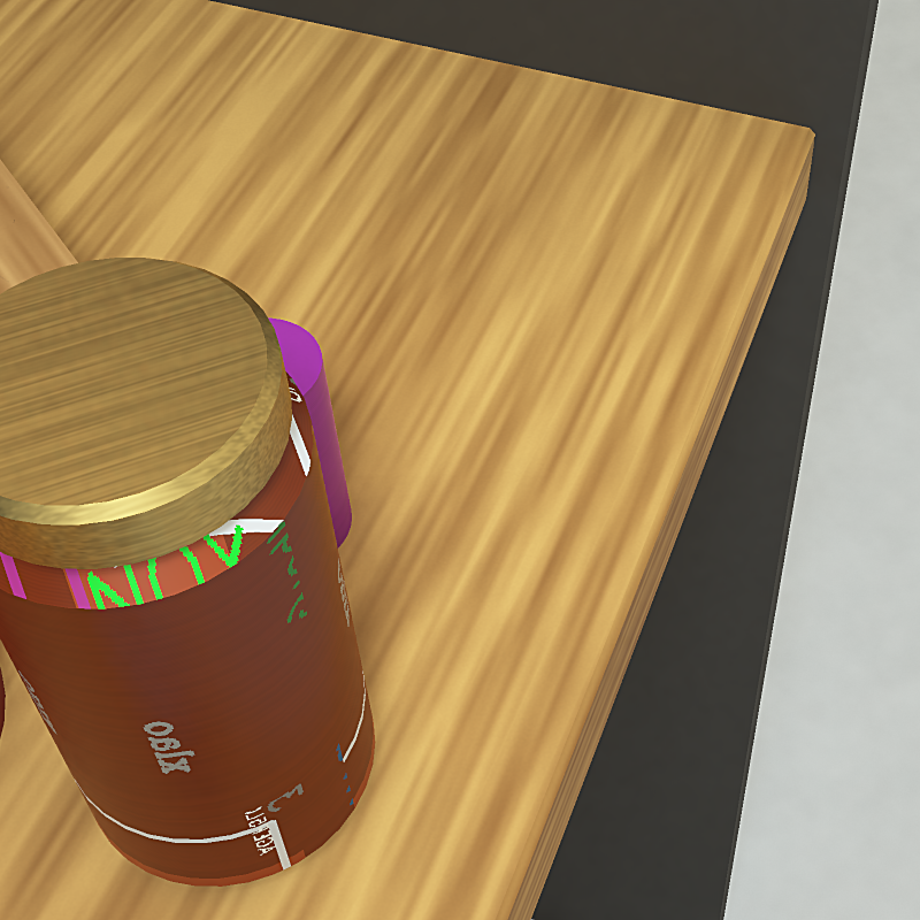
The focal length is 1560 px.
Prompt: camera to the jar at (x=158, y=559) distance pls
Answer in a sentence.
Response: Along the camera's viewing axis, the jar at (x=158, y=559) is 9.4 in out.

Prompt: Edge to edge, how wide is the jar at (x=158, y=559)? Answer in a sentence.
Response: Width-wise, the jar at (x=158, y=559) comes in at 2.3 in.

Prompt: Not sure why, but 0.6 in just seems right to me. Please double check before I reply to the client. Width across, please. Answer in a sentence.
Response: The true width of the jar at (x=158, y=559) is 2.3 in.

